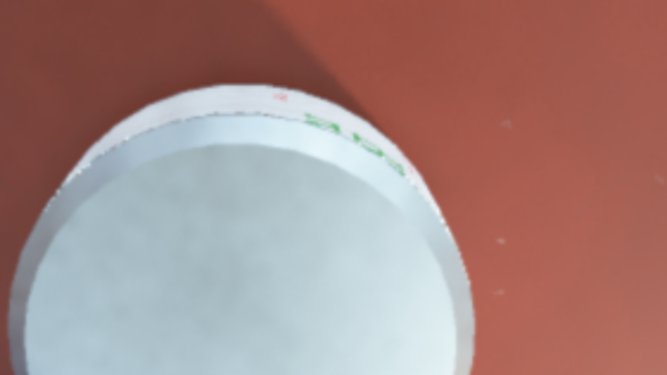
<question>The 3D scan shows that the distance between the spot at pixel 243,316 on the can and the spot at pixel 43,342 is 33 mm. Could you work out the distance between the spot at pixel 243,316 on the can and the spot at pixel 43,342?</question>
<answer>33 mm</answer>
